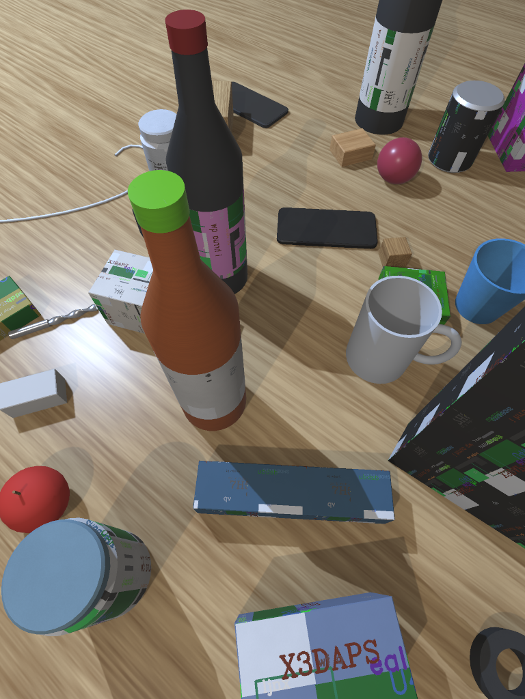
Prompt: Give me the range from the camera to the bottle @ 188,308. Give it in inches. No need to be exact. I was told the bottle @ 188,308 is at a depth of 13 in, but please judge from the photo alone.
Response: 11 in.

